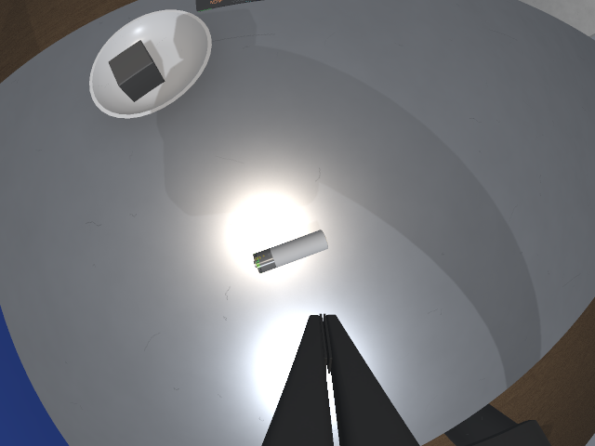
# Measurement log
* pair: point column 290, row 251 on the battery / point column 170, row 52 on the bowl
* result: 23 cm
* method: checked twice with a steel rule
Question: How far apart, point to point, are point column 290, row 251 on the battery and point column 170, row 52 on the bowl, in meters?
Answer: 0.23 meters

